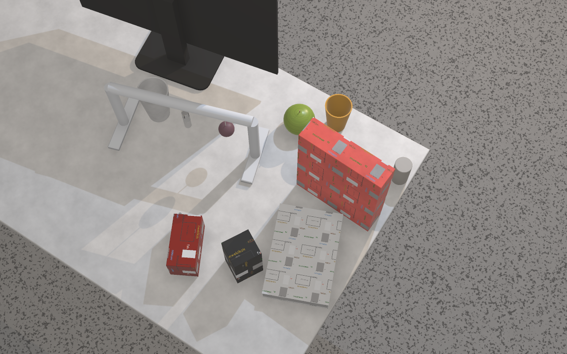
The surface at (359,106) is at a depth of 2.76 m.
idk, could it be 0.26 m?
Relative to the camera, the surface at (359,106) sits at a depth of 2.76 m.
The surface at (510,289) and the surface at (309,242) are 1.03 m apart.
